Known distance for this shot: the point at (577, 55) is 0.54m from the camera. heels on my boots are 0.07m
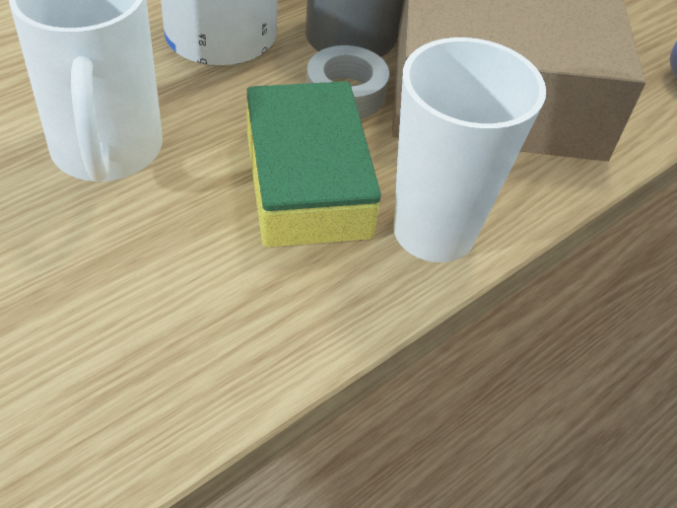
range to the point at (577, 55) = 0.54m
